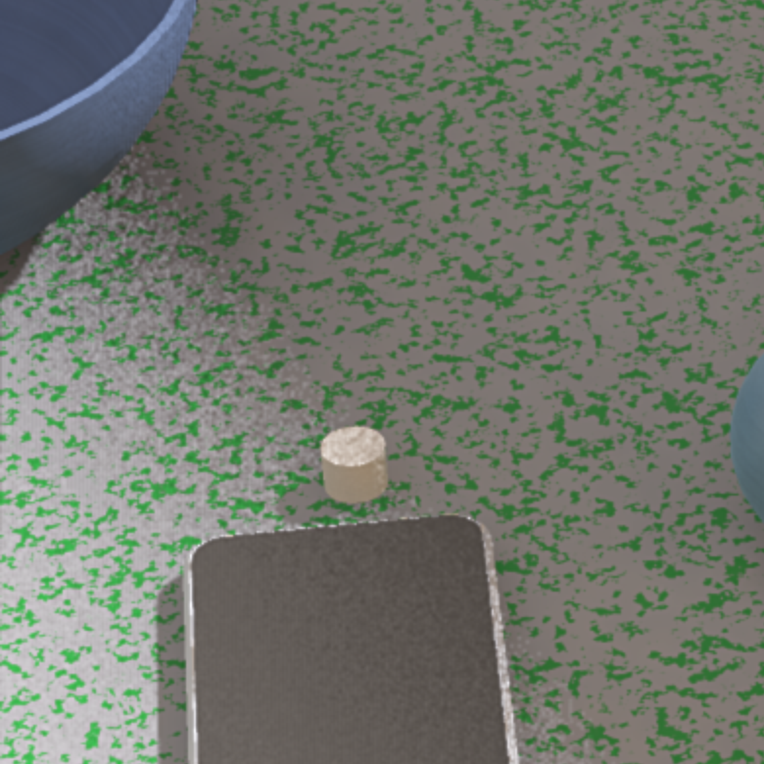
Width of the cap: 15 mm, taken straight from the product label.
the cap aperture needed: 15 mm.
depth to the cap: 1057 mm.
